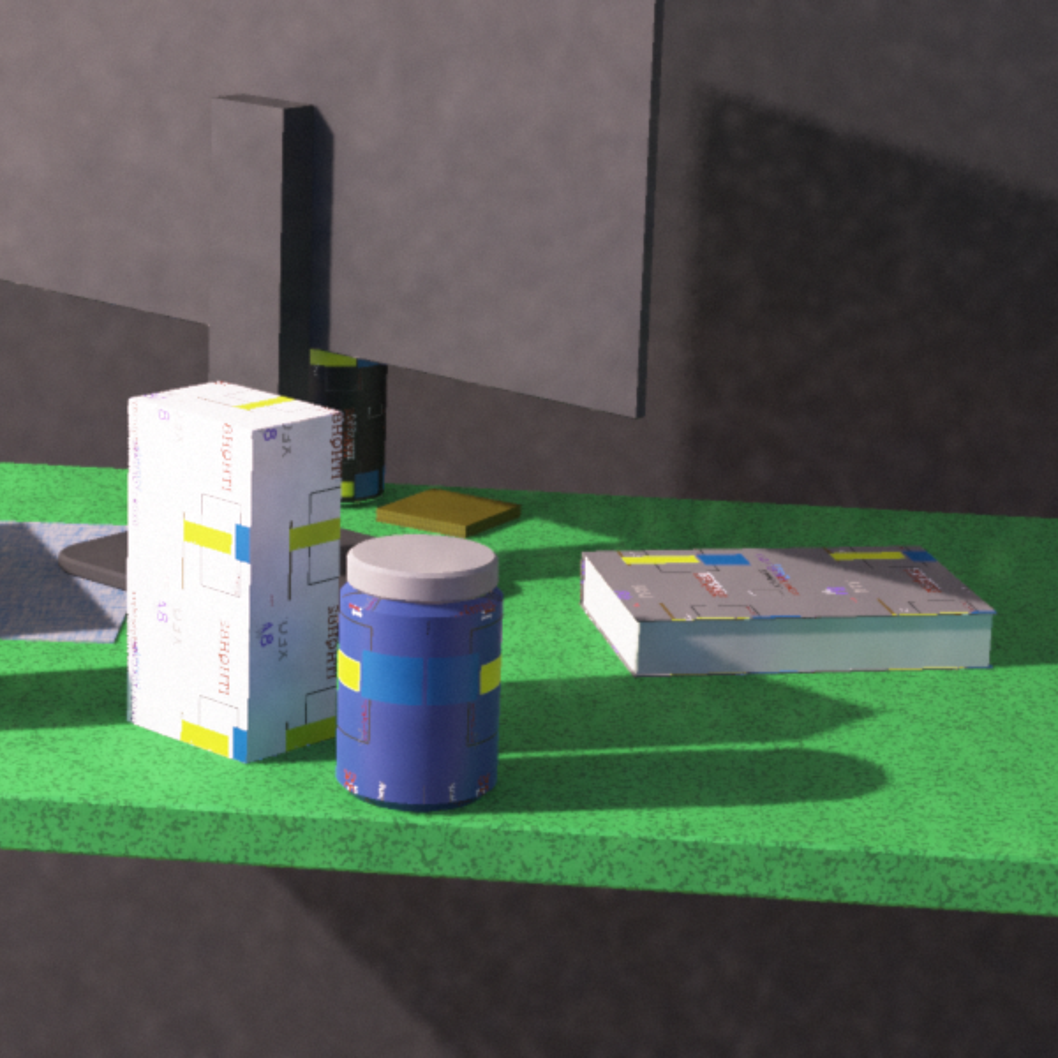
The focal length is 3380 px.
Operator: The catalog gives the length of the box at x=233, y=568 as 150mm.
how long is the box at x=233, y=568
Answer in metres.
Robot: 0.15
